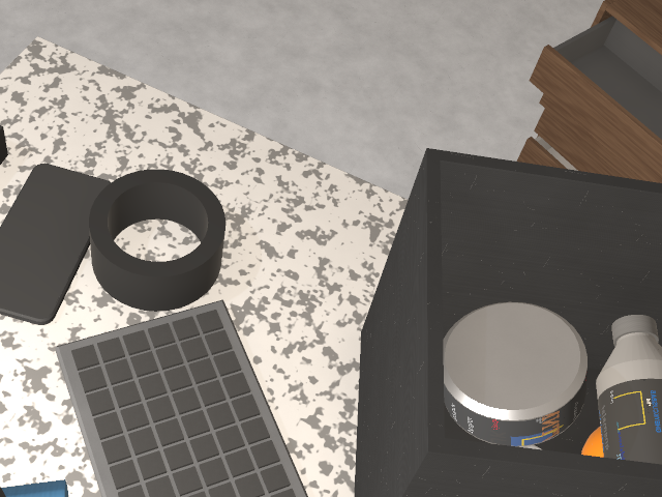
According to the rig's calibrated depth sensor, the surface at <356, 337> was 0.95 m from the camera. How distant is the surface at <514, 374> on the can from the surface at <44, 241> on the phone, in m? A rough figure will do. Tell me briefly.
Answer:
0.5 m
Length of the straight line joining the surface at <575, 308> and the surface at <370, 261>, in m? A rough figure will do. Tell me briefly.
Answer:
Straight line: 0.22 m.
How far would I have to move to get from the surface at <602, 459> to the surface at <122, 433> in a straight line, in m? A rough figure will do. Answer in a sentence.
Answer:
It comes to 0.42 m.
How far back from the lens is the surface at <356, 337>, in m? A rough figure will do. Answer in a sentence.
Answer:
It's 0.95 m away.
